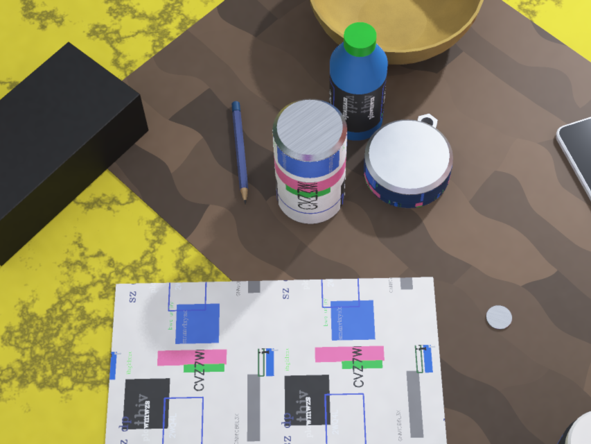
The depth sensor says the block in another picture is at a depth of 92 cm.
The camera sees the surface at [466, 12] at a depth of 116 cm.
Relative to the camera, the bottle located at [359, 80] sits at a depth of 104 cm.
